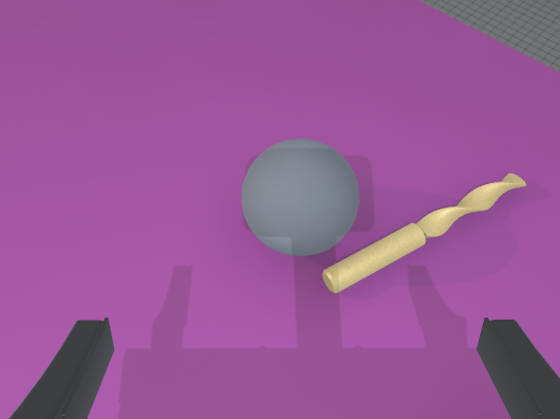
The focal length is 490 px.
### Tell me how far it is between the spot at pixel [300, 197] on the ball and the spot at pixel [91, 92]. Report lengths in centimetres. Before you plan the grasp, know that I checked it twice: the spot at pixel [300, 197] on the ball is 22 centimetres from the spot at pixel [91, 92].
22

